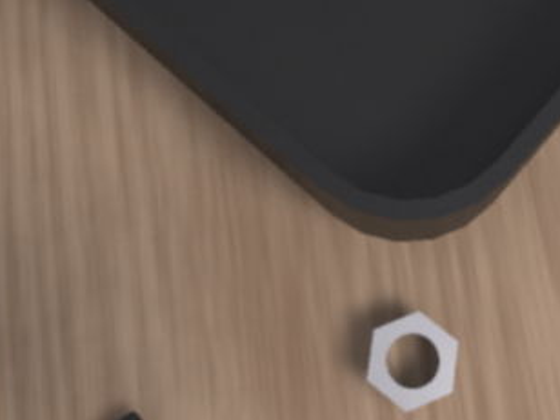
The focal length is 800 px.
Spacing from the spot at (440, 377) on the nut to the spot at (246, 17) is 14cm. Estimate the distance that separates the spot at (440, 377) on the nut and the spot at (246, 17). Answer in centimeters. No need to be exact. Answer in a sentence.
As the crow flies, the spot at (440, 377) on the nut to the spot at (246, 17) is 14cm.
